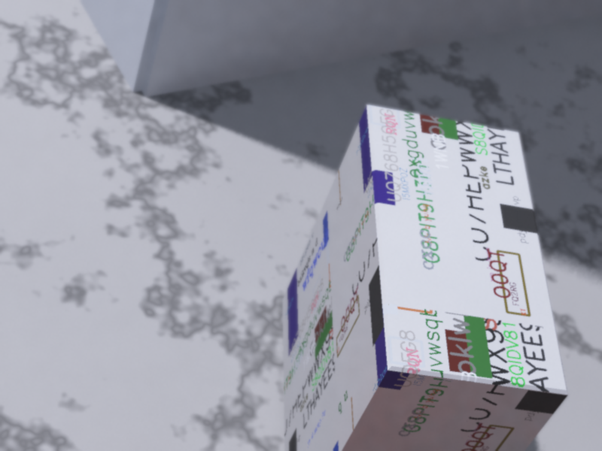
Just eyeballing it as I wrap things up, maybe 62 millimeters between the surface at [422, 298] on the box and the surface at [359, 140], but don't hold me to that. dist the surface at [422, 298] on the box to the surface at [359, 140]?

63 millimeters

